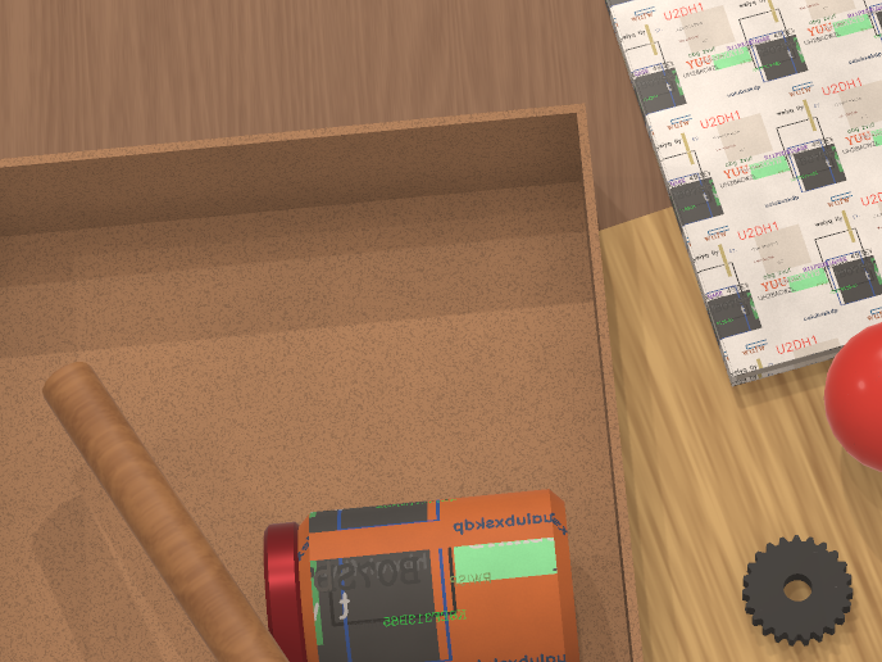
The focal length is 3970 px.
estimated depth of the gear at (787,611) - 1.74 meters
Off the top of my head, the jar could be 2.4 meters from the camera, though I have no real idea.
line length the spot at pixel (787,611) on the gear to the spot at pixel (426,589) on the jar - 0.17 meters
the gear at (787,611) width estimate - 0.05 meters
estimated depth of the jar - 1.67 meters
